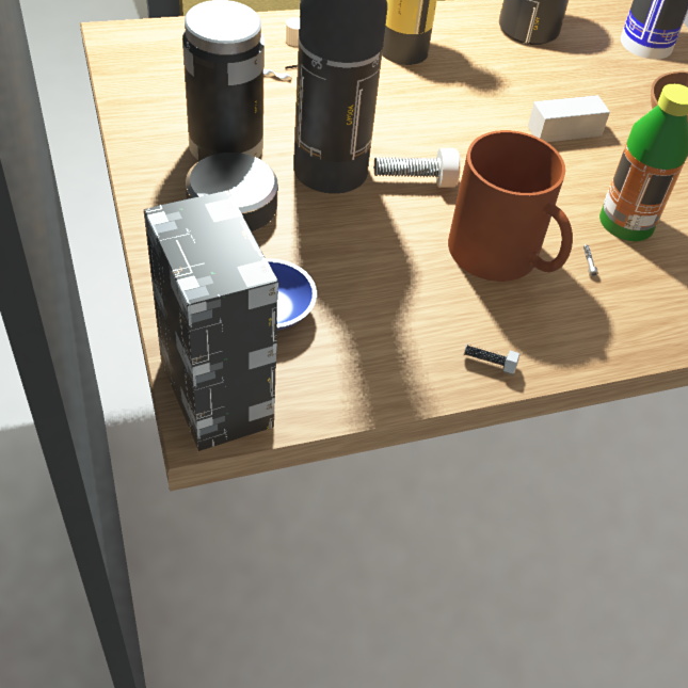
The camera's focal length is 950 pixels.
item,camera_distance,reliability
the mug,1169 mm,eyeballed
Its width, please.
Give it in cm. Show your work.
Distance from the camera ≈ 83.8 cm
Edges: (457, 195), (569, 220)
Span in the image = √((569 - 457)² + (220 - 195)²) = 115 px
Real span = distance from the camera · span in the image / focal length = 83.8 · 115 / 950 = 10.1 cm
